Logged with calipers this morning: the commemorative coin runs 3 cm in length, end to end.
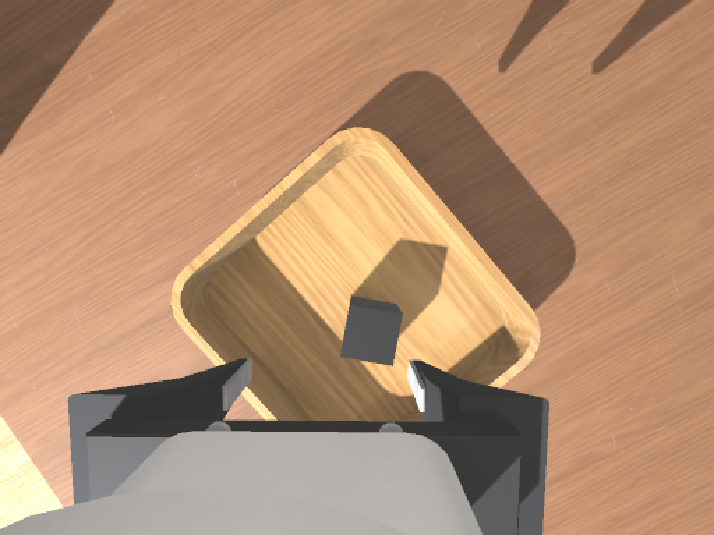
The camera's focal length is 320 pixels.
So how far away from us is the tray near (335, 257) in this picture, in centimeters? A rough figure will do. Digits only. 26
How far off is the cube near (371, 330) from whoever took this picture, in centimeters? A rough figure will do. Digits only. 22
